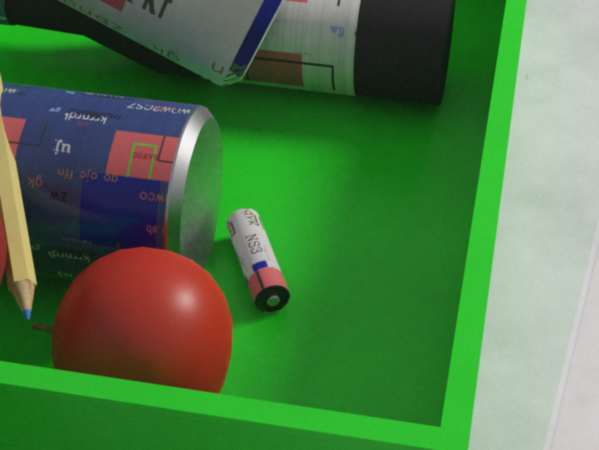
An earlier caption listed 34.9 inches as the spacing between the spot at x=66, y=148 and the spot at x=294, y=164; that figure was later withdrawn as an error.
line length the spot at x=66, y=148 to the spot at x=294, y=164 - 5.4 inches
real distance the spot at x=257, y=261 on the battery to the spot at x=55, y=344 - 4.2 inches
